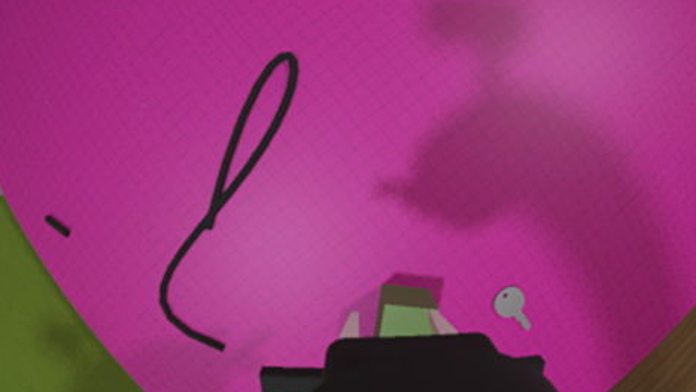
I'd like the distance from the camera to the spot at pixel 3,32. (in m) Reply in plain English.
0.265 metres from the camera.
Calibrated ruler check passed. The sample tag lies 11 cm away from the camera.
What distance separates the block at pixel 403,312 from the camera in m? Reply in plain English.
I'd say 0.238 metres.
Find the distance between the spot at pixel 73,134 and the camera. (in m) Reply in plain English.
Somewhere near 0.274 metres.
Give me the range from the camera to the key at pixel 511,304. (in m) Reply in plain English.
It's about 0.275 metres away.
